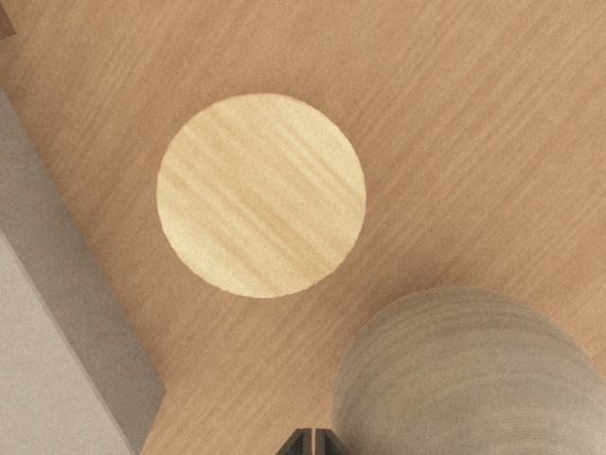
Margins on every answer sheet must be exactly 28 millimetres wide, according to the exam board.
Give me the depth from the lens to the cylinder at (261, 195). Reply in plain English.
Somewhere near 99 millimetres.
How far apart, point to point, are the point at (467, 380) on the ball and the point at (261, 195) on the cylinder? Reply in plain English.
Looks like 57 millimetres.
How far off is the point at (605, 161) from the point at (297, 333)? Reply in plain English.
About 104 millimetres.
